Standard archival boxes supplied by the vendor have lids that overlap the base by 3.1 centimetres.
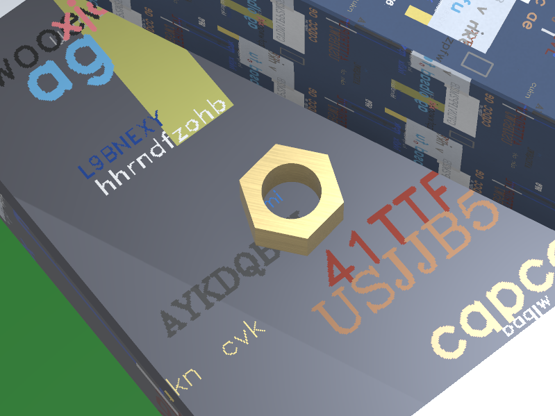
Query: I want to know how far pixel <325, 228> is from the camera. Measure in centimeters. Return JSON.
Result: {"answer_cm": 93.7}
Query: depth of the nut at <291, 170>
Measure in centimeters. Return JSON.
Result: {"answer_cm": 94.2}
